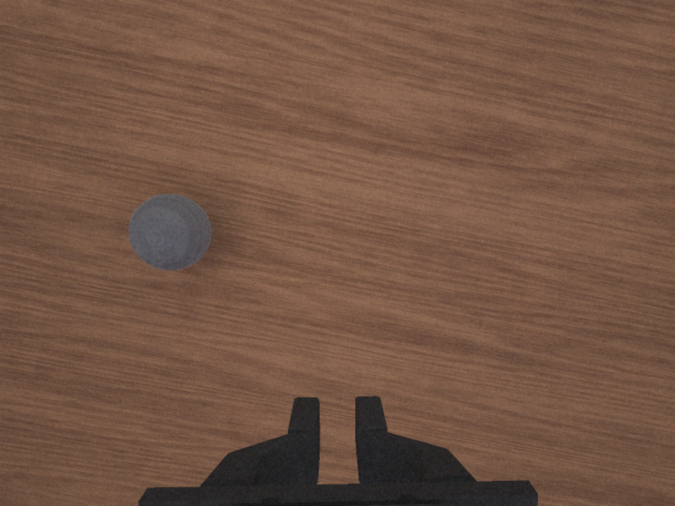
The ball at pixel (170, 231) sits 191mm from the camera.
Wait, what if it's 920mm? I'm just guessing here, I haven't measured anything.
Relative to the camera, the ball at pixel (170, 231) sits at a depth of 191mm.
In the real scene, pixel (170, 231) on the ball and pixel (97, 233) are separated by 70mm, point to point.
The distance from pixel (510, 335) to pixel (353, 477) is 135mm.
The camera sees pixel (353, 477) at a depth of 261mm.
